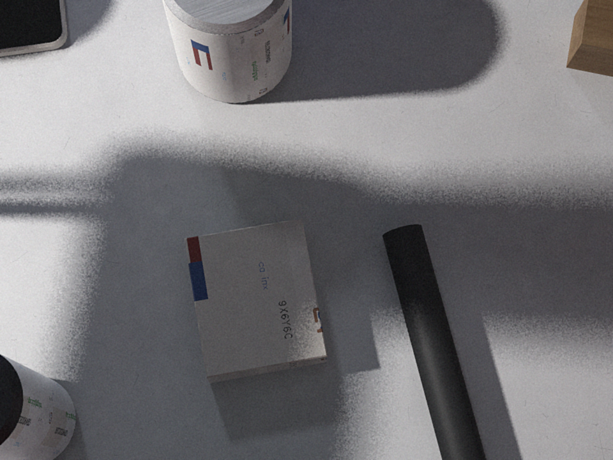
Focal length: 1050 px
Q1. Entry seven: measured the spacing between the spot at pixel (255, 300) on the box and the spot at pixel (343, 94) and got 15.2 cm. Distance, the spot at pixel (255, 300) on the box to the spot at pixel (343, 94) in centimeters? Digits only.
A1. 15.2

